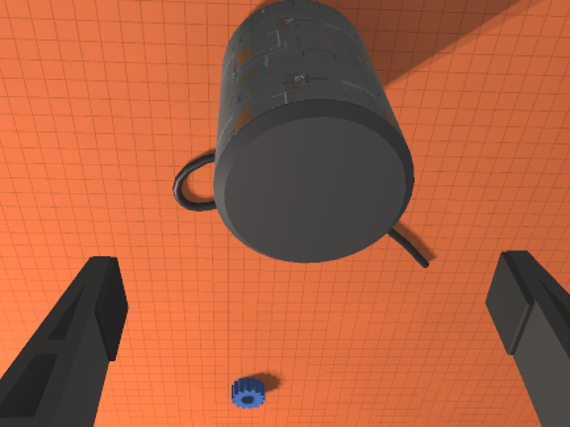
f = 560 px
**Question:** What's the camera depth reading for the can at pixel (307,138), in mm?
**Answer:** 188

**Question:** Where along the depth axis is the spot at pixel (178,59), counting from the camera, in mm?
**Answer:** 283

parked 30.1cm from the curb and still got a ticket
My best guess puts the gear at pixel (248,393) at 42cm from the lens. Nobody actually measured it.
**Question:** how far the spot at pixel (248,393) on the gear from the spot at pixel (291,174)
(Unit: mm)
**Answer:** 296

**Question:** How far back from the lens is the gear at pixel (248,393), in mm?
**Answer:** 446

